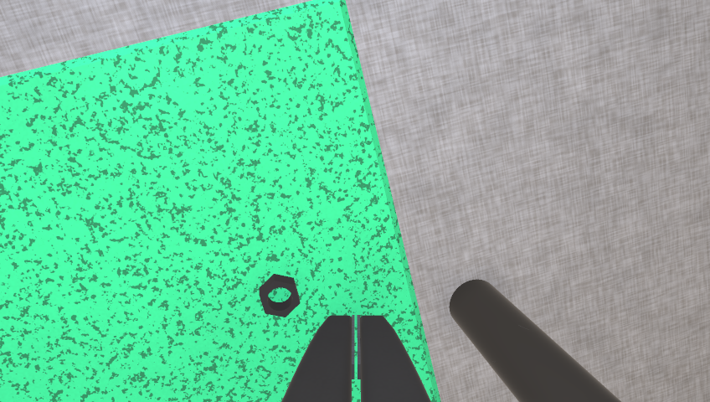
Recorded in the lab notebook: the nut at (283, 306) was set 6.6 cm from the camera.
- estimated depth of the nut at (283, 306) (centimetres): 6.6
